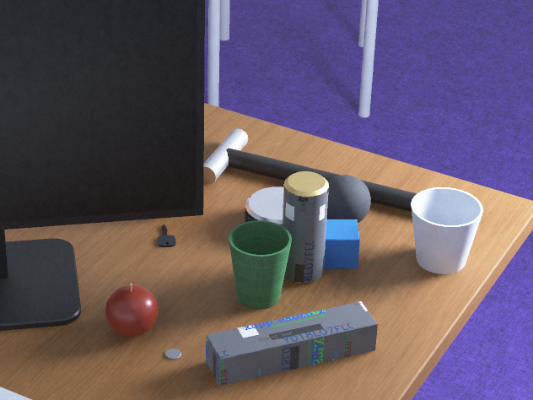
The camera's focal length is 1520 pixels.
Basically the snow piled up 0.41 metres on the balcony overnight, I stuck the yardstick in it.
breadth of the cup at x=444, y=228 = 0.08 metres
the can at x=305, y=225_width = 0.05 metres
